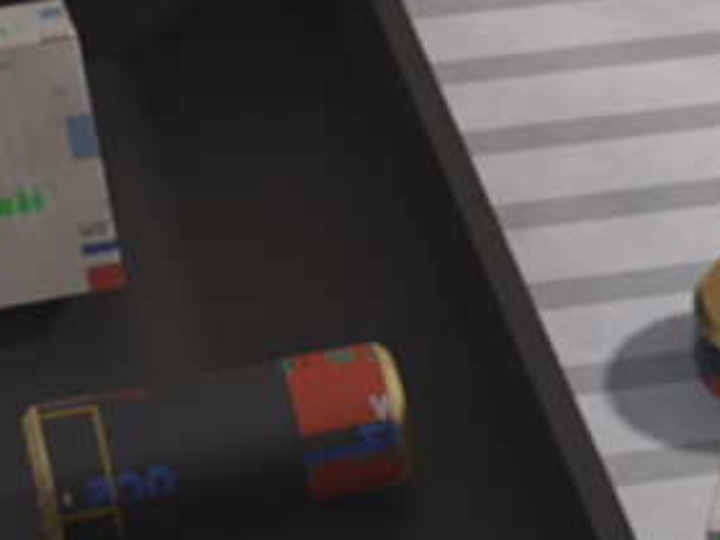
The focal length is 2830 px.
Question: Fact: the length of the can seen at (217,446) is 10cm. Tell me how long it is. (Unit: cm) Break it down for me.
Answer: Actual span ≈ 10.0 cm (from the question)
Answer: 10.0 cm
